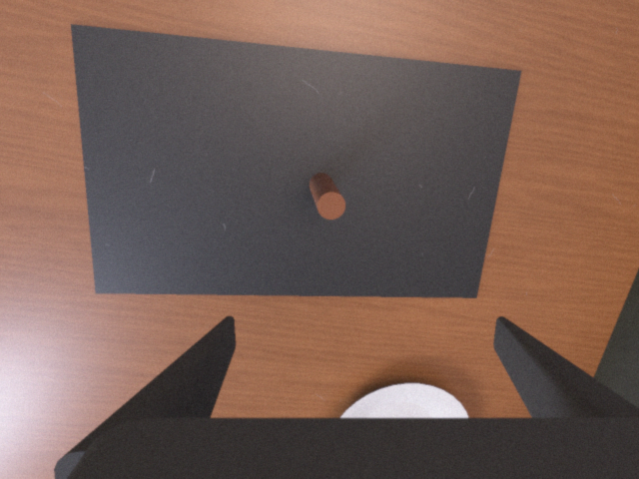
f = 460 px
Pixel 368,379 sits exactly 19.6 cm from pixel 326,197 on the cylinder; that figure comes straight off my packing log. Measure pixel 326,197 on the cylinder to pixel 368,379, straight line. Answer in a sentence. You said it's 19.6 cm.
